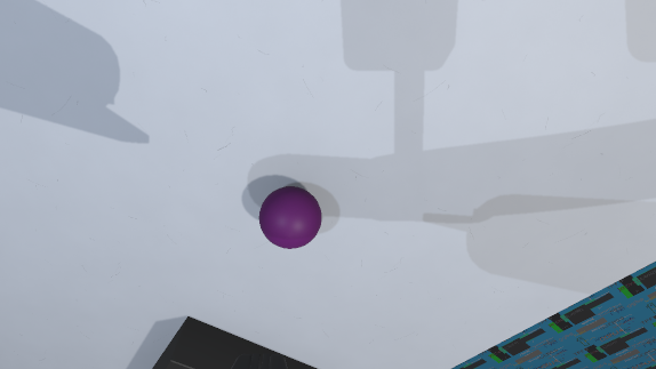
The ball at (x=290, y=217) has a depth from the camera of 24.2 centimeters.
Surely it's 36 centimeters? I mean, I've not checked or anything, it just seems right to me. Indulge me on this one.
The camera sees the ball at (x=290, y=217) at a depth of 24.2 centimeters.
